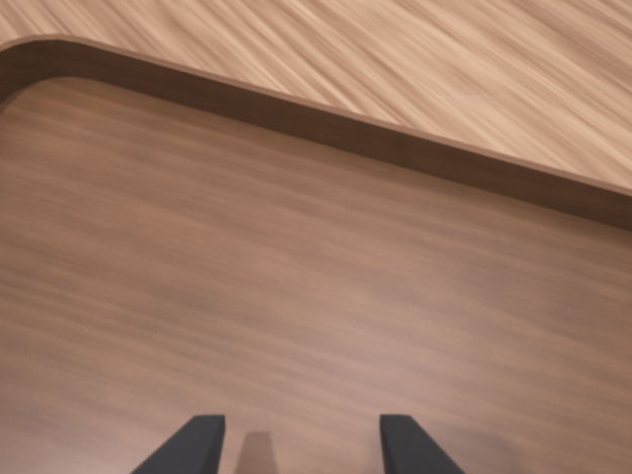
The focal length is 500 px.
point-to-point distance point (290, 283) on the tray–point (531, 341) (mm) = 81
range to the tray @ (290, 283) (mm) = 168
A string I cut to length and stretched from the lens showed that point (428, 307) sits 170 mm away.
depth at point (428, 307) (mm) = 170
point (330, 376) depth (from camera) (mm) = 155
